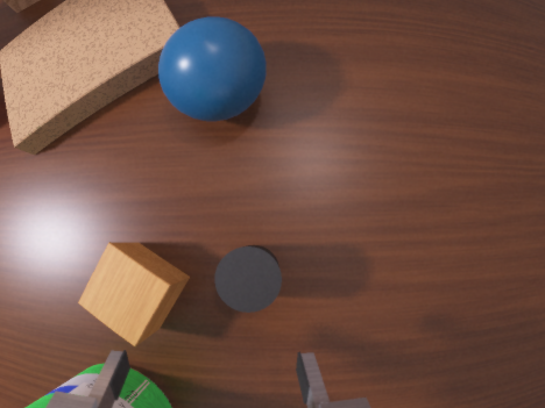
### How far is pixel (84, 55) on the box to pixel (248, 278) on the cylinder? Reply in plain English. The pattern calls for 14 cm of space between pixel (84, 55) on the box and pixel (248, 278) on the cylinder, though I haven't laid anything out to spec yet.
The Euclidean distance from pixel (84, 55) on the box to pixel (248, 278) on the cylinder measures 16.9 cm.

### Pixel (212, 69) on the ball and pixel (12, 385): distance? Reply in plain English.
As the crow flies, pixel (212, 69) on the ball to pixel (12, 385) is 26.5 cm.

